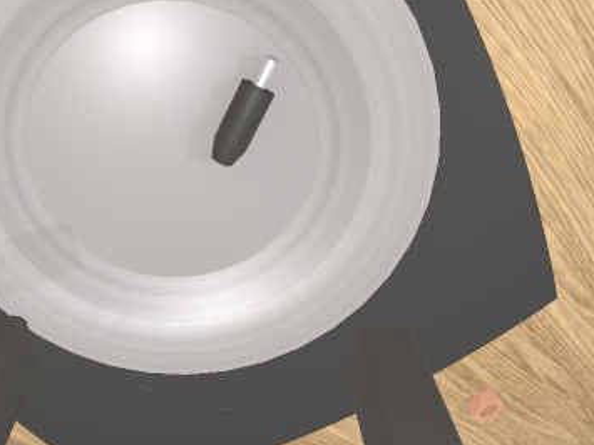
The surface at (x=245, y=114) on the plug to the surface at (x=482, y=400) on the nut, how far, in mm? I'd say 226 mm.
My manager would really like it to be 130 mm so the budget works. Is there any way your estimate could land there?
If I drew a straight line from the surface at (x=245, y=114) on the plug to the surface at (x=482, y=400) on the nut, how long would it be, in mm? Straight line: 226 mm.
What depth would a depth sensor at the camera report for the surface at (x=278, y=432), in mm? Close to 257 mm.
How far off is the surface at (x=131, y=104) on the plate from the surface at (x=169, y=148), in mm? Close to 21 mm.
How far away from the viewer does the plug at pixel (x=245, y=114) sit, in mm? Looks like 150 mm.
